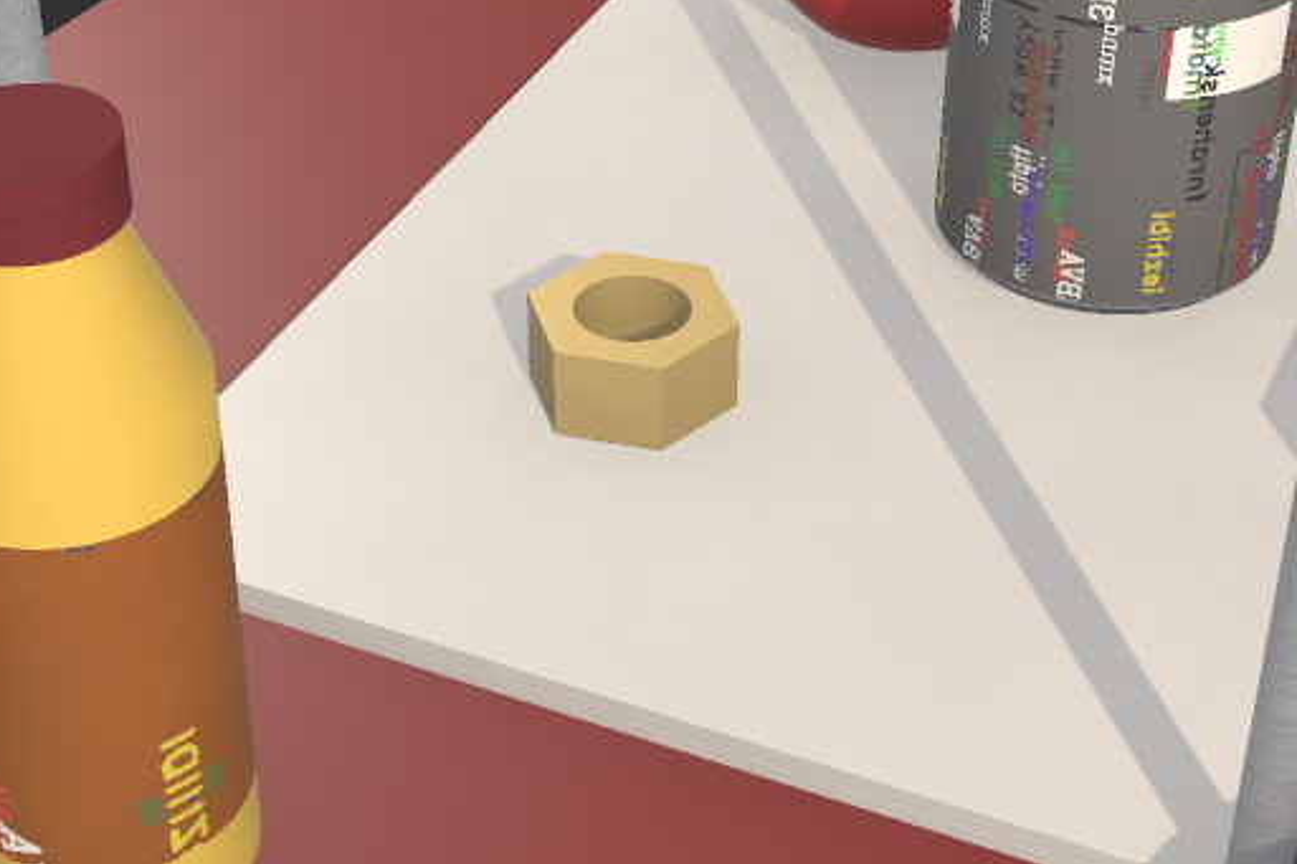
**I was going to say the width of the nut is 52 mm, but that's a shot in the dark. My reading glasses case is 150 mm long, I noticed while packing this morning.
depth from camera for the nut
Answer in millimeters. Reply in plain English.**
Its depth is about 533 mm.

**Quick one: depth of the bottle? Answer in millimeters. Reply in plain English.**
I'd estimate 397 mm.

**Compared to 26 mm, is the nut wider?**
yep

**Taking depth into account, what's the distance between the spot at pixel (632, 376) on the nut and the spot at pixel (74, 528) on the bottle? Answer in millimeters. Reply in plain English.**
~164 mm

